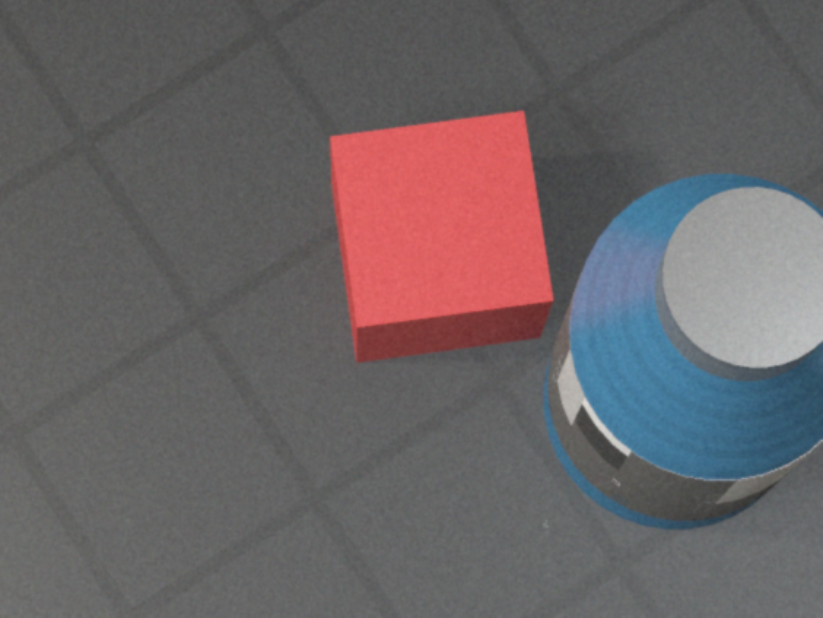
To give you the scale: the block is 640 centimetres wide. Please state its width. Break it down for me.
640 centimetres can't be right, so I'll go by the picture.
Distance from the camera ≈ 55.3 cm
Edge pixels: (342, 250), (540, 223)
Apparent size = √((540 - 342)² + (250 - 223)²) = 200 px
Focal length ≈ 2870 px
Actual size = distance from the camera × apparent size / focal length = 55.3 × 200 / 2870 = 3.9 cm
